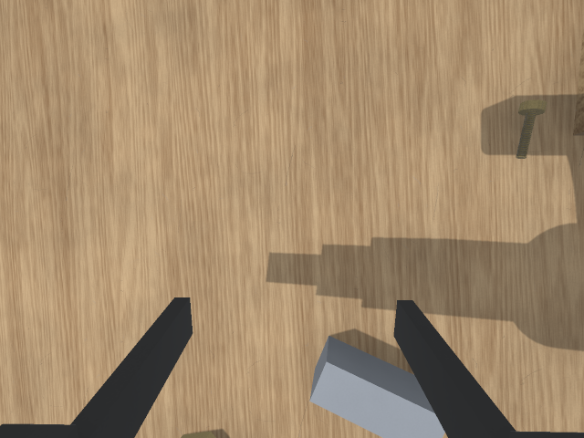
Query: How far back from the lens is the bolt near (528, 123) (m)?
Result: about 0.163m
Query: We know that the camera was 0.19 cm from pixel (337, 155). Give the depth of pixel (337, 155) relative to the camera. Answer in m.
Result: About 0.188m, going by the photo. Is 0.19 cm a typo?
